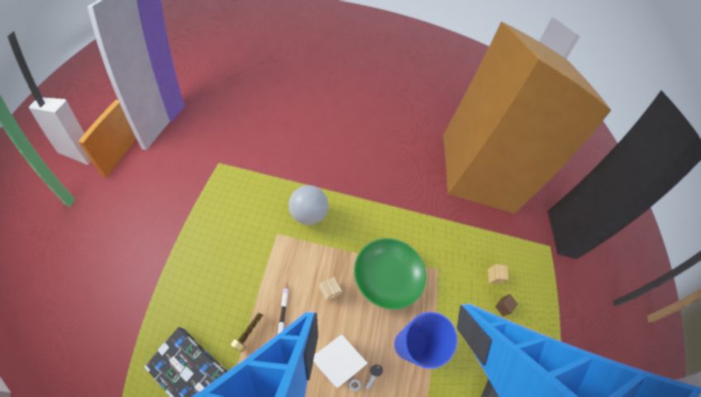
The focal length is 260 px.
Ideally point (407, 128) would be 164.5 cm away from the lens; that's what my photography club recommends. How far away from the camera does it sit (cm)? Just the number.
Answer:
168.7
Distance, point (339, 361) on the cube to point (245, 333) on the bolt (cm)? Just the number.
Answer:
13.9
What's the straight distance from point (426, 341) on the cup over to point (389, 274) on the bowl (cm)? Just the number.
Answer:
12.9
